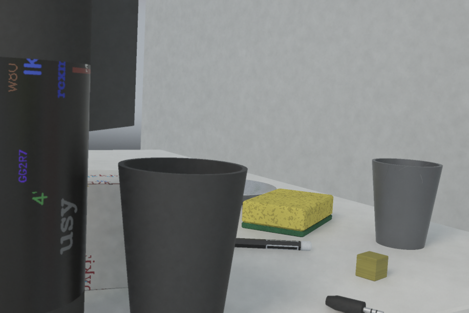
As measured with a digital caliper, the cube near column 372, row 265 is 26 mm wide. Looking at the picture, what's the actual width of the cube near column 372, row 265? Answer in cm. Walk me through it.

True size = 2.6 cm (as stated)
There's nothing to calculate: the width is 2.6 cm.
